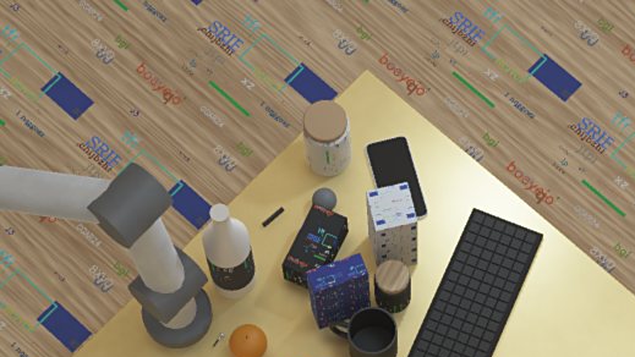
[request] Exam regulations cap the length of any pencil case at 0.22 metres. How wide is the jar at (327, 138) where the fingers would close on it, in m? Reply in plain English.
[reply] The width of the jar at (327, 138) is 0.08 metres.
